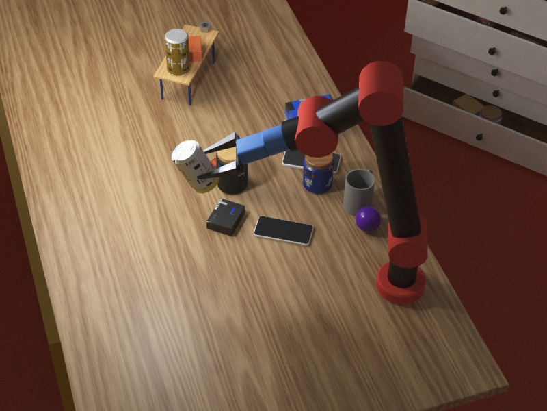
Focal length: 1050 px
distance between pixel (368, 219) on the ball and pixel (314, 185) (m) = 0.2
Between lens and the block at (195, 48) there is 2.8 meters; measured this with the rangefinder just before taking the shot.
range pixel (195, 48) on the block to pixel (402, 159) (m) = 0.91
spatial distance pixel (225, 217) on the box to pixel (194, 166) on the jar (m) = 0.39
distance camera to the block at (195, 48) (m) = 2.8
